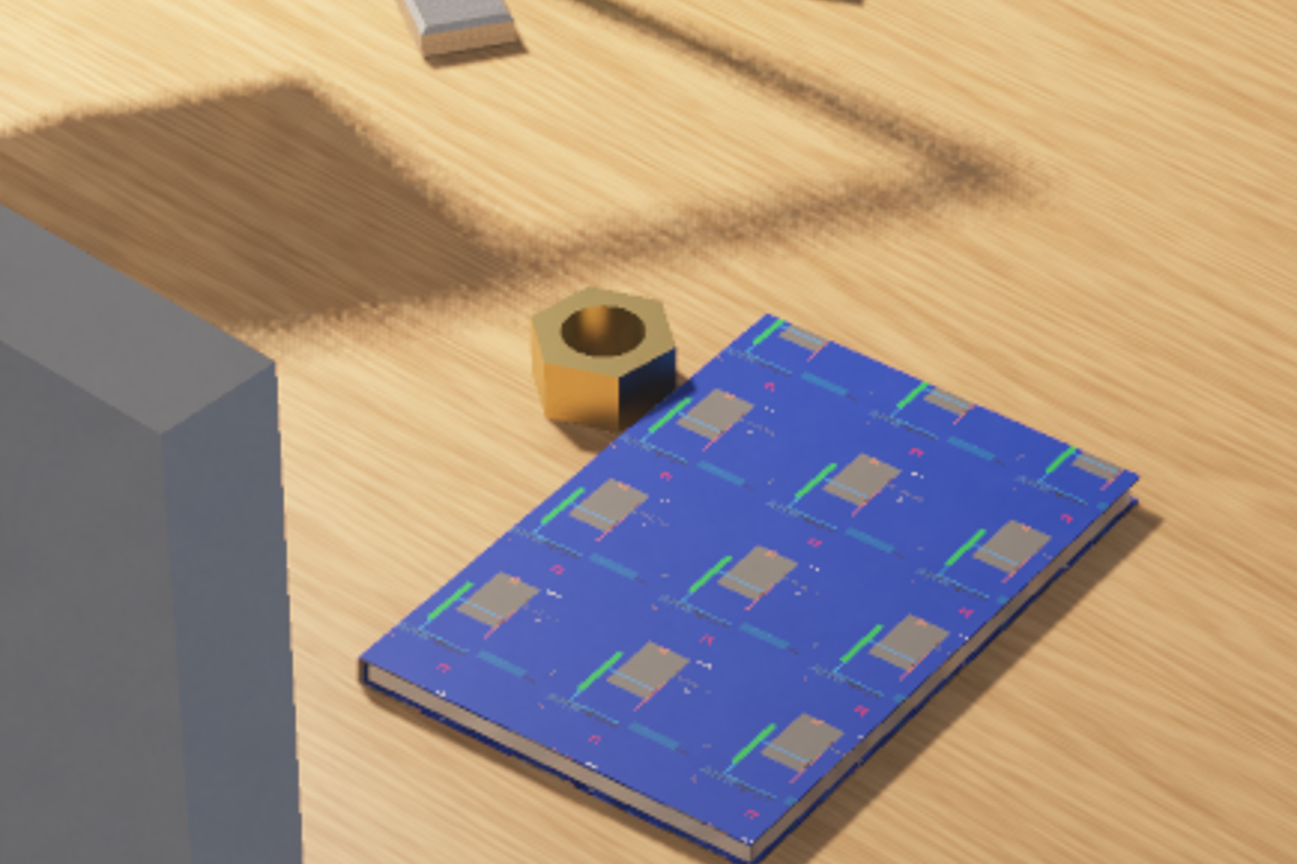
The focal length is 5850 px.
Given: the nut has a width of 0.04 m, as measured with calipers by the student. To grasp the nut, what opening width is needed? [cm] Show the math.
Actual size = 4.0 cm (from the question)
No estimate is needed, so the answer is 4.0 cm.
